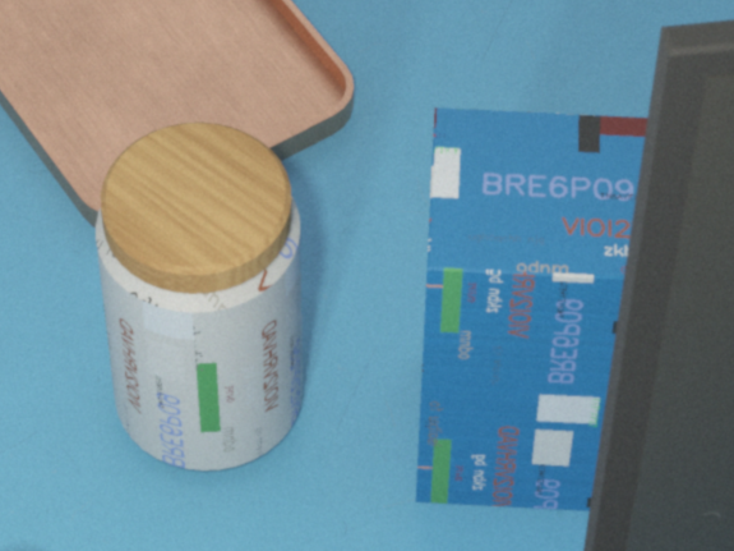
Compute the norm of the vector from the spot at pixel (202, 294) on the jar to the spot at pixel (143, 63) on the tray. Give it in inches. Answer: 8.9 inches
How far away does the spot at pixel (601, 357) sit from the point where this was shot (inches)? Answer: 37.4 inches
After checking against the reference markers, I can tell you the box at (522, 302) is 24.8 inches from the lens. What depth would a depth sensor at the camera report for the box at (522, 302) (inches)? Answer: 24.8 inches
